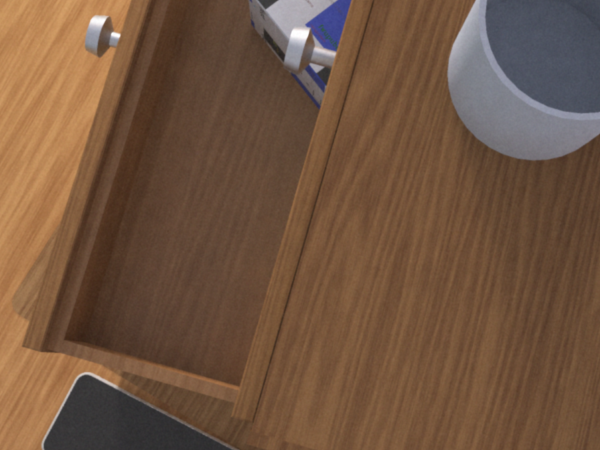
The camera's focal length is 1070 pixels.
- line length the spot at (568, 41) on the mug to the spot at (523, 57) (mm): 25
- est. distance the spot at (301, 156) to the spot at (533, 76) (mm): 219
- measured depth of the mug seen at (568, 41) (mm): 551
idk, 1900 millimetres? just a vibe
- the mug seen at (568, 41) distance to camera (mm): 551
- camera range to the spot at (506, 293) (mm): 538
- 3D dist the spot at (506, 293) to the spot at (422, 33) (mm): 142
